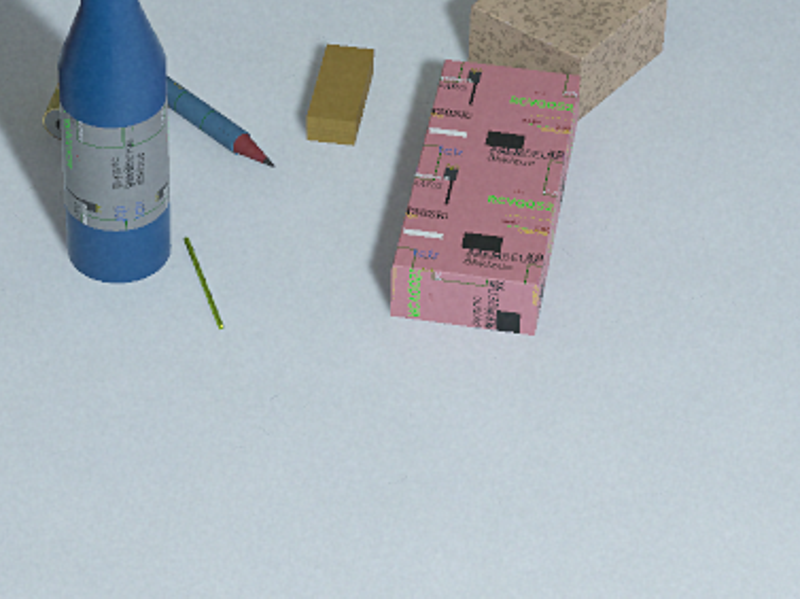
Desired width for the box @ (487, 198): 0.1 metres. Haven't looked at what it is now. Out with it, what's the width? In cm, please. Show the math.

Depth ~ 183.0 cm
Opposite edges: (414, 181), (559, 210)
Apparent size = sqrt((559 - 414)**2 + (210 - 181)**2) = 148 px
Focal length ~ 3220 px
Real size = depth * apparent size / focal length = 183.0 * 148 / 3220 = 8.4 cm
